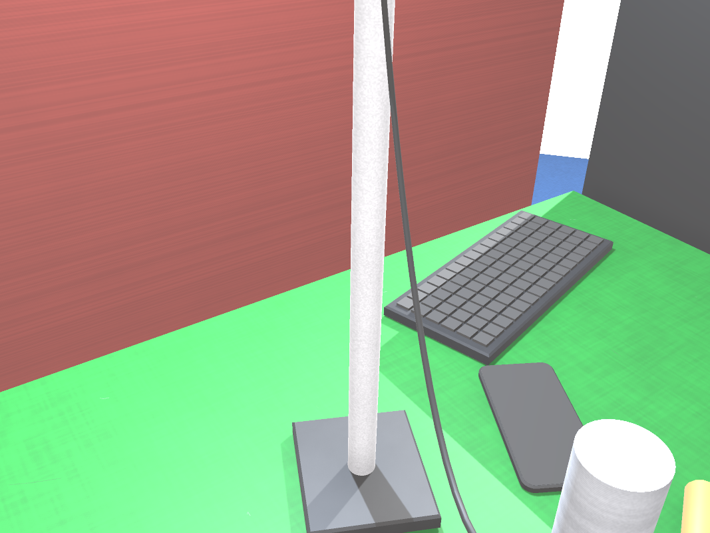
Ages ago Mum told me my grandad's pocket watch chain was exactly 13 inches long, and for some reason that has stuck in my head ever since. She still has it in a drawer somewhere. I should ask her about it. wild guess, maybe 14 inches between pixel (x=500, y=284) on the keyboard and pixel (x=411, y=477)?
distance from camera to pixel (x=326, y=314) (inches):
31
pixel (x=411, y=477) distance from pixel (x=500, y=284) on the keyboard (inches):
12
